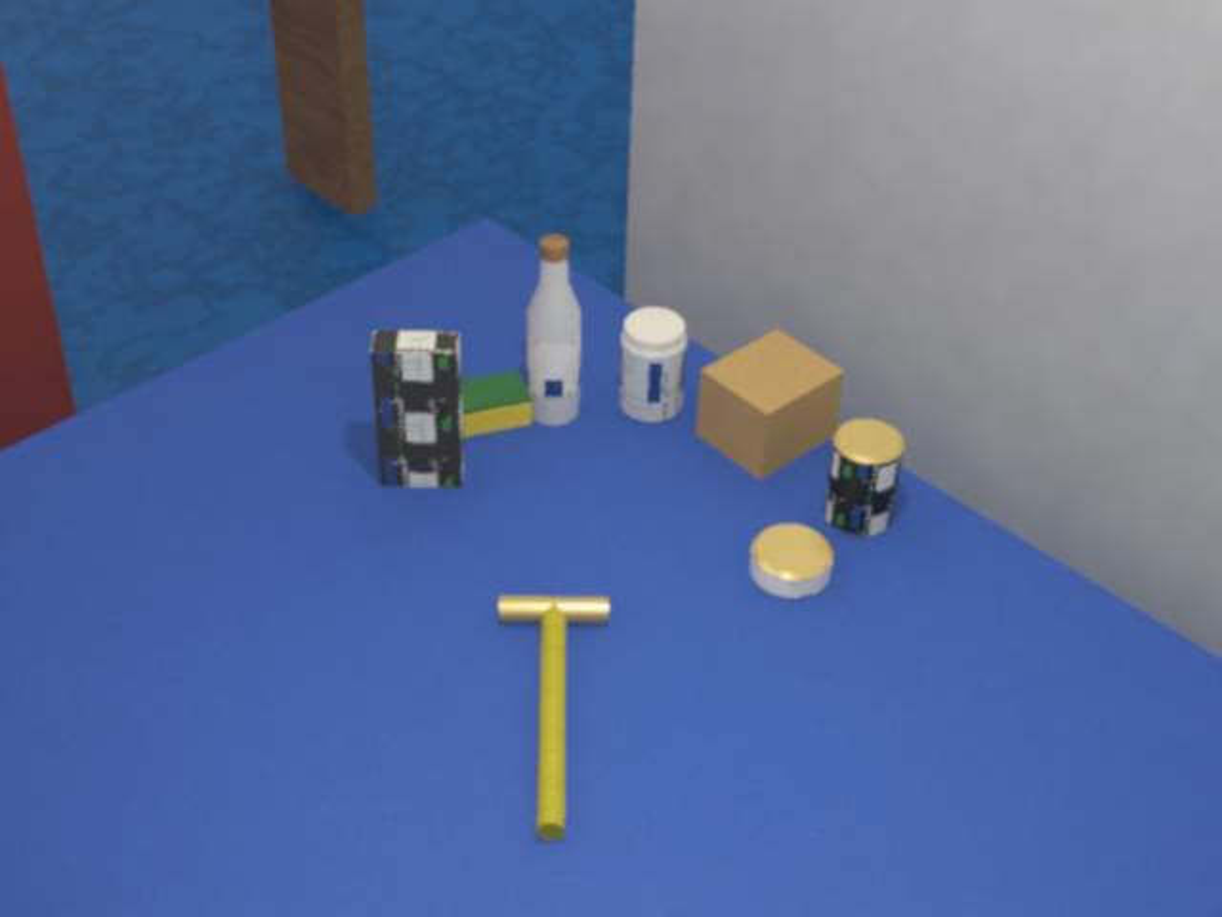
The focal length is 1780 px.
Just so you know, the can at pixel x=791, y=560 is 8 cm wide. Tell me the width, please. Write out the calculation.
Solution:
Physical span ≈ 8.0 cm (your figure)
No estimate is needed, so the answer is 8.0 cm.
